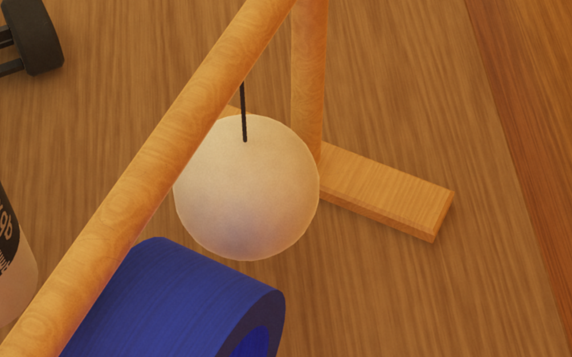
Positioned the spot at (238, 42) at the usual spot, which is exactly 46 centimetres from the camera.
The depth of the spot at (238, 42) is 46 centimetres.
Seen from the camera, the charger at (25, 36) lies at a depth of 71 centimetres.
